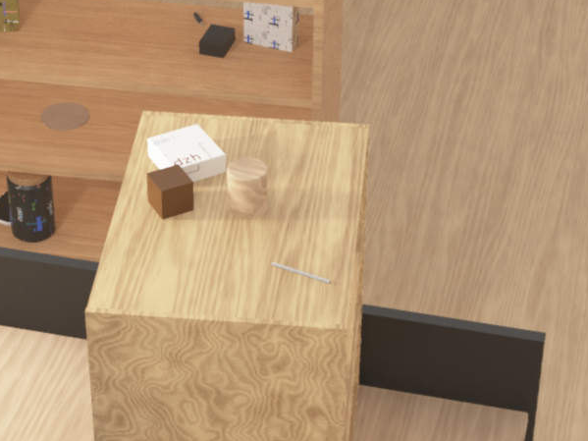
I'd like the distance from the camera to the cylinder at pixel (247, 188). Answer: Depth: 2.21 metres.
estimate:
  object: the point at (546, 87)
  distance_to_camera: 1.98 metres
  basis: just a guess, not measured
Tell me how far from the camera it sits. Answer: About 5.04 metres.
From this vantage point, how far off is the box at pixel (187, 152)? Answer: The camera is 2.3 metres from the box at pixel (187, 152).
